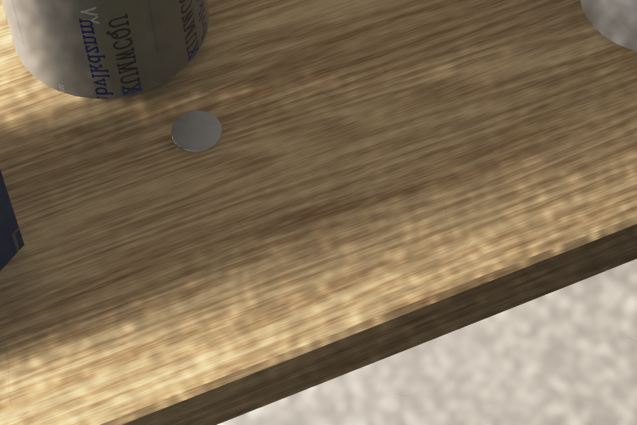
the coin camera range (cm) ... 64.4
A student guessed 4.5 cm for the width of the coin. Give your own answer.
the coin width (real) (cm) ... 1.9
